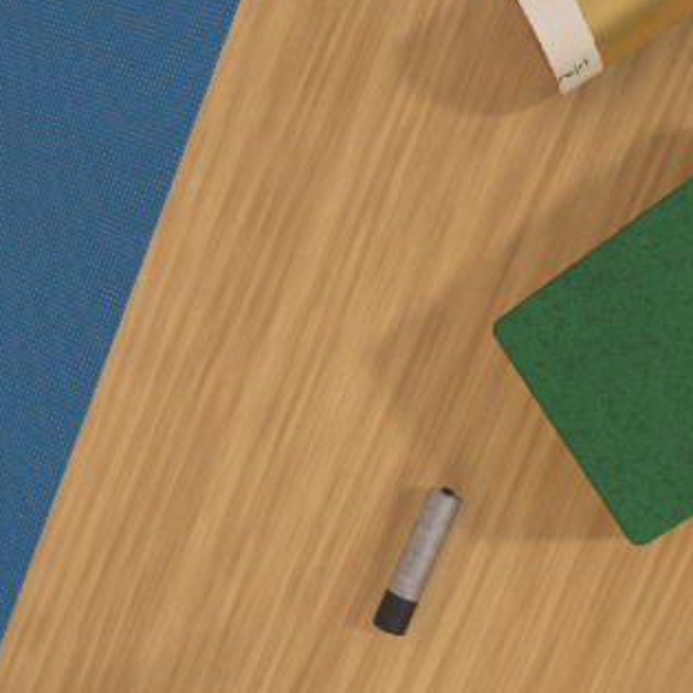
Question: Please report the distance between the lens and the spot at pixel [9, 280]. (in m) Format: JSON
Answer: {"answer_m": 1.348}

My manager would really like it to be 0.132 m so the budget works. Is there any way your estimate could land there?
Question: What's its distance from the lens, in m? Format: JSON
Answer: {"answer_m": 1.348}

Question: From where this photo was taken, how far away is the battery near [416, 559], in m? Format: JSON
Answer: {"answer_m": 0.228}

